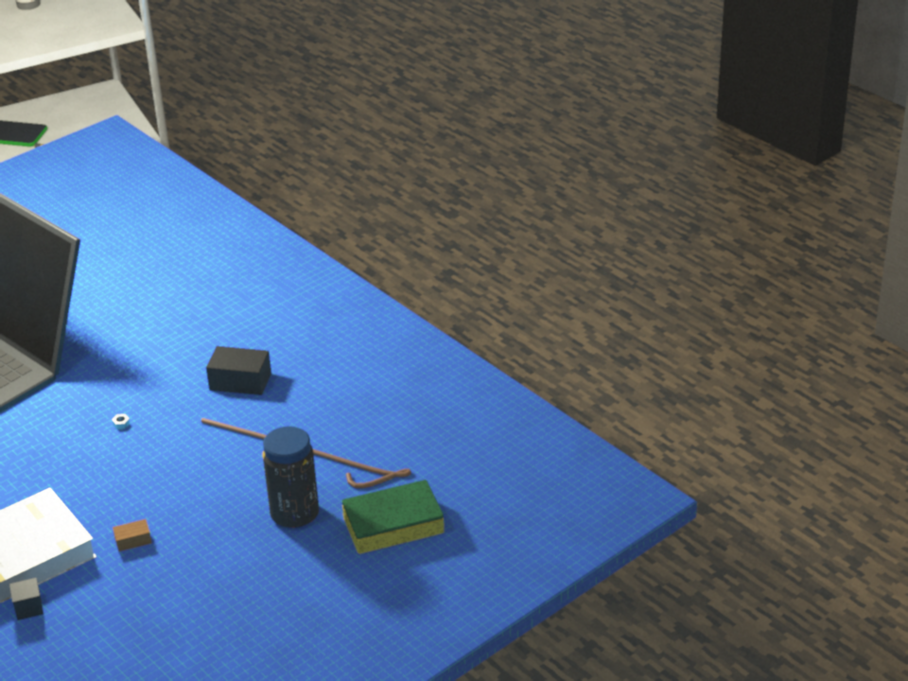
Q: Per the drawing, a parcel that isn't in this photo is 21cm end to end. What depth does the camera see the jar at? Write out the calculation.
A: Actual size: about 12.9 cm
Edge pixels: (284, 426), (296, 527)
Size in the image = sqrt((296 - 284)^2 + (527 - 426)^2) = 102 px
Focal length: about 1780 px
Distance = focal length * actual size / size in the image = 1780 * 12.9 / 102 = 225.1 cm
